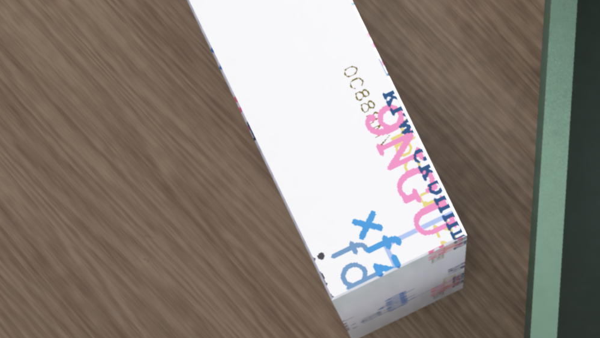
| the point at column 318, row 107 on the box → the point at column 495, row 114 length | 0.272 m |
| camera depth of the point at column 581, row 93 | 1.394 m |
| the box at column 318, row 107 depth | 1.137 m |
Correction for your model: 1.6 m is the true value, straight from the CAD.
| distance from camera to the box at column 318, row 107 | 1.6 m |
